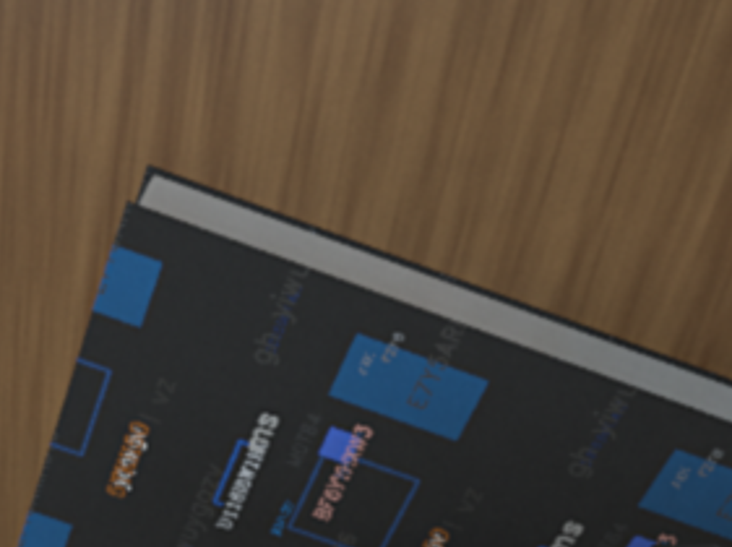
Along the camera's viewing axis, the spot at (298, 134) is 22.2 cm out.
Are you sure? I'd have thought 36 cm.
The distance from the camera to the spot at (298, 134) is 22.2 cm.
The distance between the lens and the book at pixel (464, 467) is 22.6 cm.
